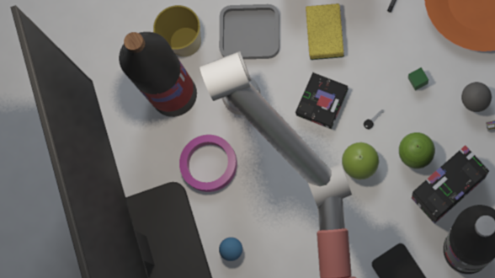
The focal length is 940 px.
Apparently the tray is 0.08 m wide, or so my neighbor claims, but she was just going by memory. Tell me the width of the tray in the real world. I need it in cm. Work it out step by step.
Distance from the camera ≈ 182.2 cm
Edge pixels: (219, 32), (279, 32)
Span in the image = 279 - 219 = 60 px
True span = distance from the camera * span in the image / focal length = 182.2 * 60 / 940 = 11.6 cm
